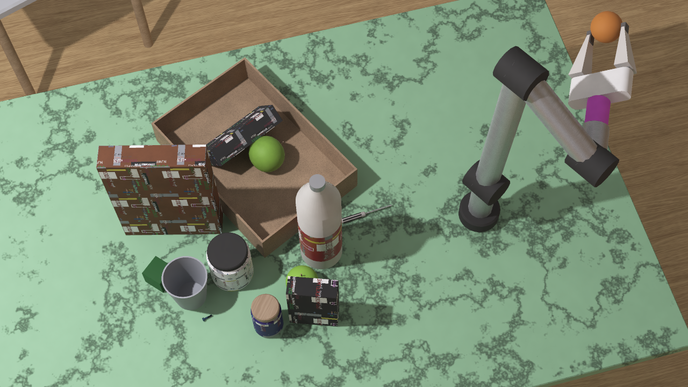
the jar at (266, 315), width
0.06 m
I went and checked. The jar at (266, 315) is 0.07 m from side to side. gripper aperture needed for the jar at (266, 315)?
0.07 m
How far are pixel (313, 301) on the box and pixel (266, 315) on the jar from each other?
0.12 m
